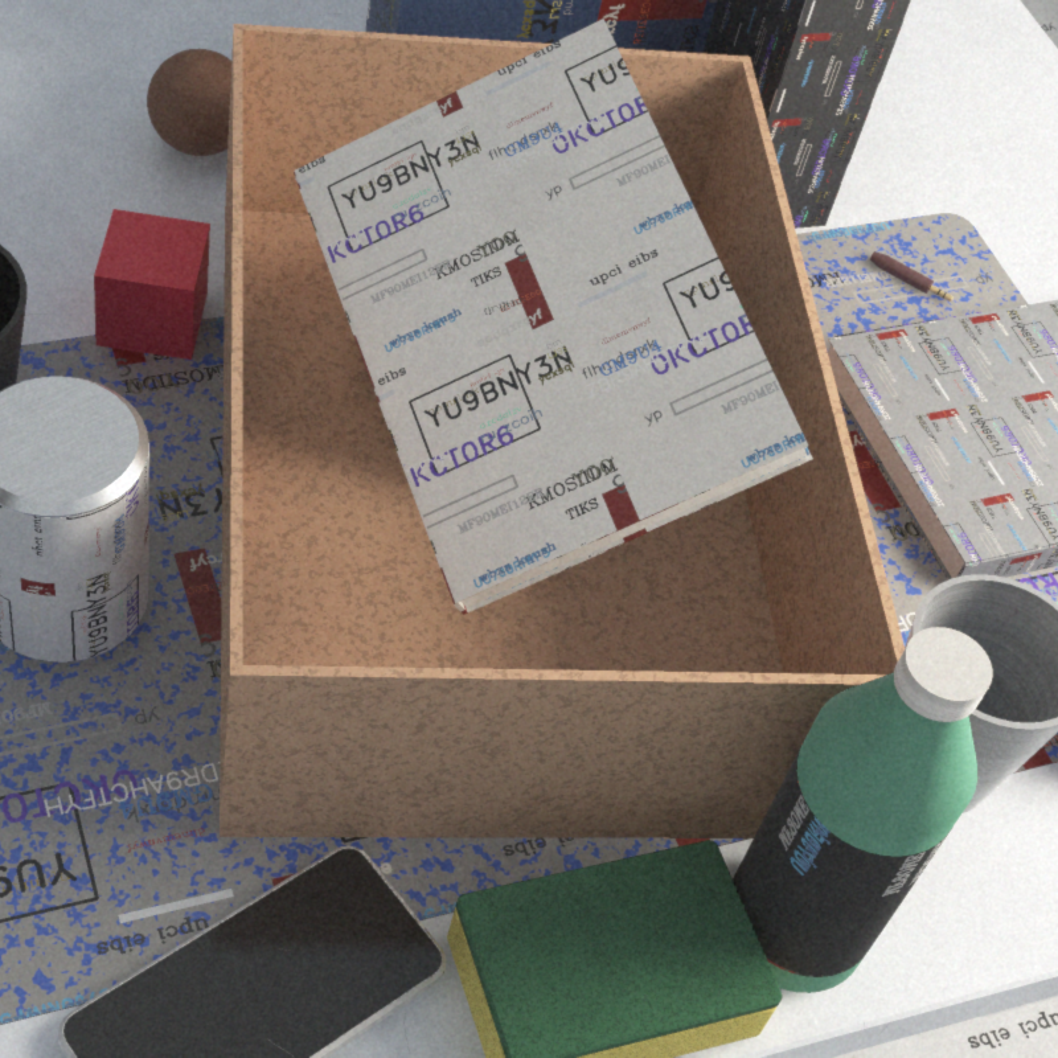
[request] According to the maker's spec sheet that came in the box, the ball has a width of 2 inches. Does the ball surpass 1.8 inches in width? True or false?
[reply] true
